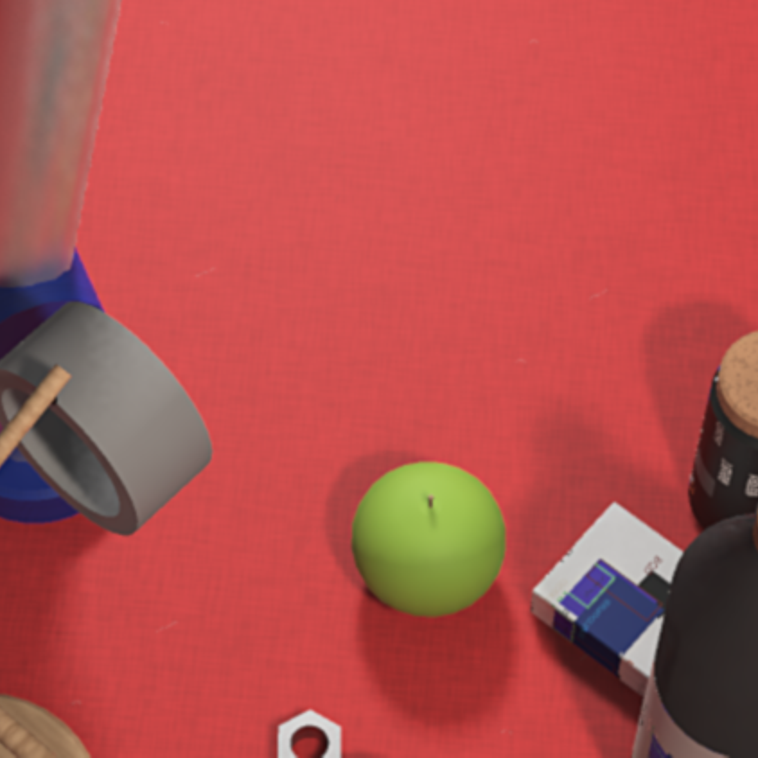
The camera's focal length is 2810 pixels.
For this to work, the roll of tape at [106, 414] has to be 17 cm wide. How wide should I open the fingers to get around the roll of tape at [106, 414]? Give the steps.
Distance ~ 125.7 cm
Endpoints: (26, 338), (172, 496)
Apparent size = sqrt((172 - 26)**2 + (496 - 338)**2) = 215 px
Actual size = distance * apparent size / focal length = 125.7 * 215 / 2810 = 9.6 cm
